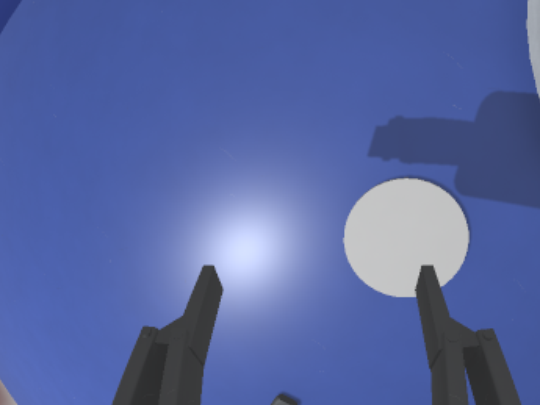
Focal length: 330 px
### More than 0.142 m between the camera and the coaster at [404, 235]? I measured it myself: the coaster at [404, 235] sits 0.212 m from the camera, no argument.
Yes.

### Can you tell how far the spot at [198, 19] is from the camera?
0.235 m.

